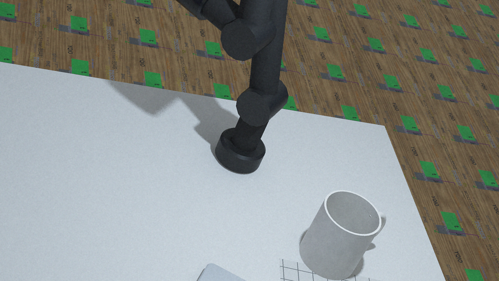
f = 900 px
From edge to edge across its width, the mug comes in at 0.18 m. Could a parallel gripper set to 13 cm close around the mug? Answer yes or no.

No

